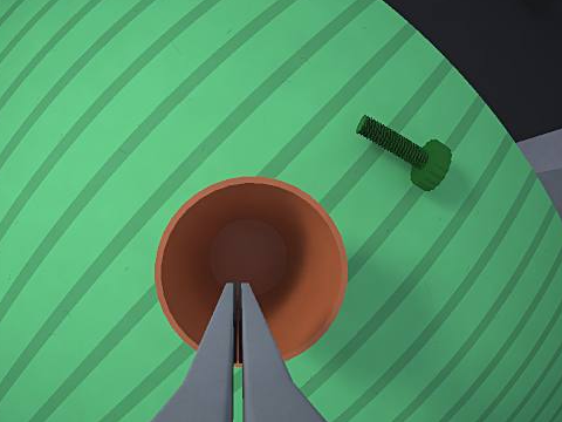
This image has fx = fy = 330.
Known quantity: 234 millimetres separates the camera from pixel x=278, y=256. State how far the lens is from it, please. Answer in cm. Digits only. 23.4
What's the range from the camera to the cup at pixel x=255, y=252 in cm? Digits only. 23.2
